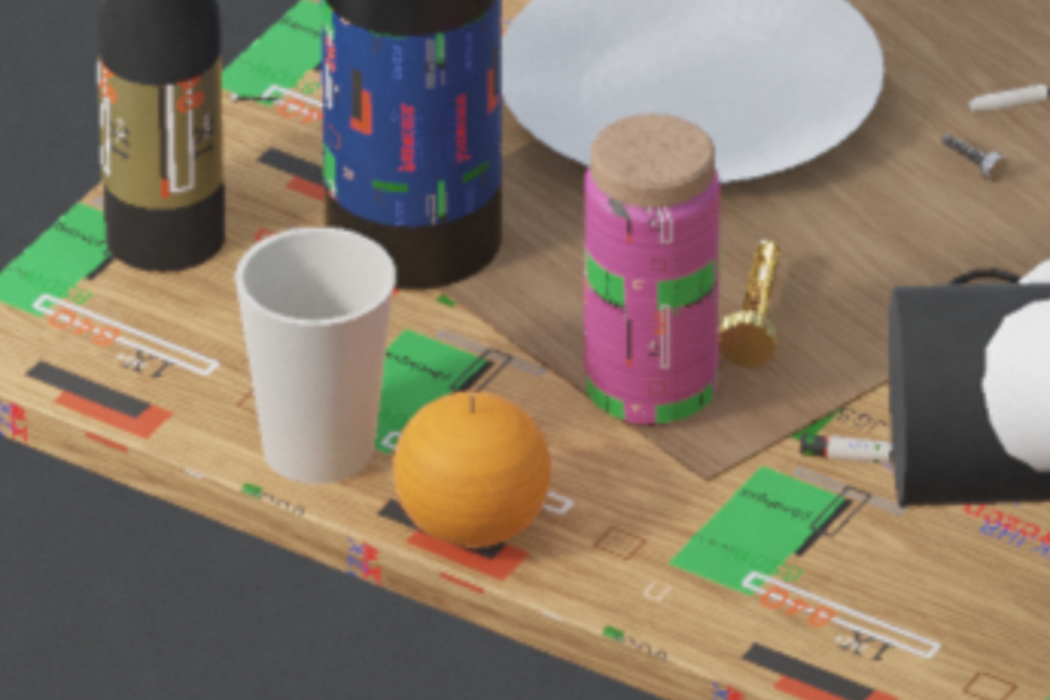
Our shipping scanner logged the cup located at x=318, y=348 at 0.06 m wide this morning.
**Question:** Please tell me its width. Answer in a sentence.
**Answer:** The cup located at x=318, y=348 has a width of 0.06 m.

